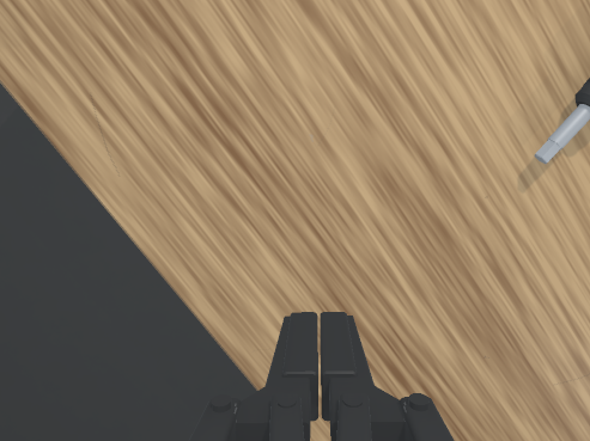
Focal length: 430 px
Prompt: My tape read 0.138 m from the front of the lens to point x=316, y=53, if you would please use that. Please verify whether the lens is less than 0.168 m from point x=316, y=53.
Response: Yes.

